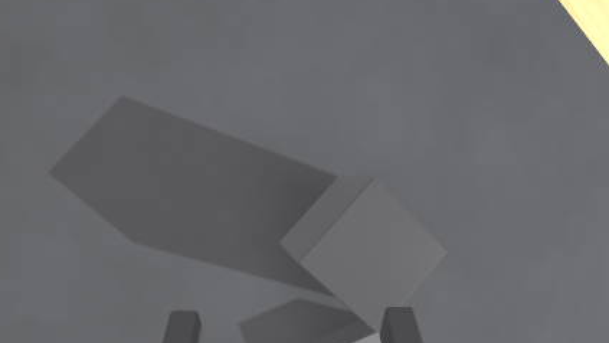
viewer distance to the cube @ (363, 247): 14 cm
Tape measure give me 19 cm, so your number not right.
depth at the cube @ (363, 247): 19 cm
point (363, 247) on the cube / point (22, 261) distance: 19 cm
